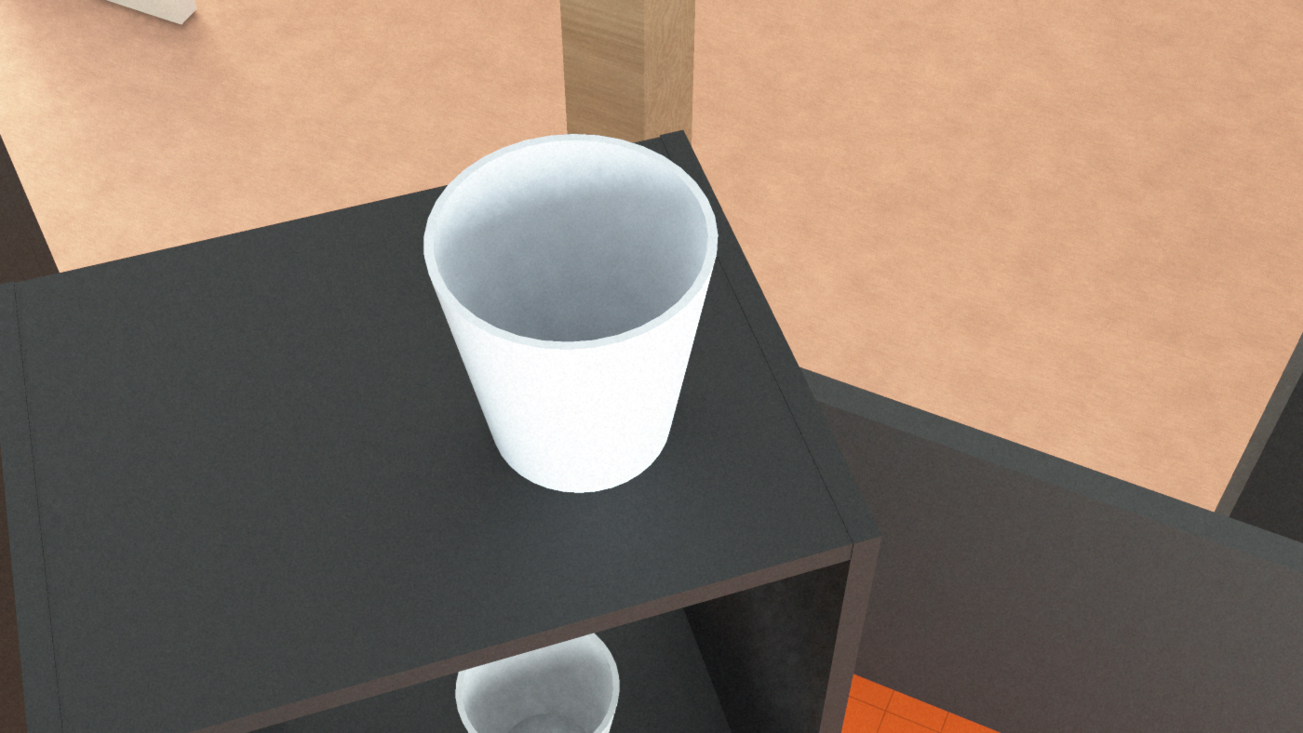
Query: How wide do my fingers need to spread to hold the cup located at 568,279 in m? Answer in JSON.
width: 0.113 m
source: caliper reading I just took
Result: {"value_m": 0.113}
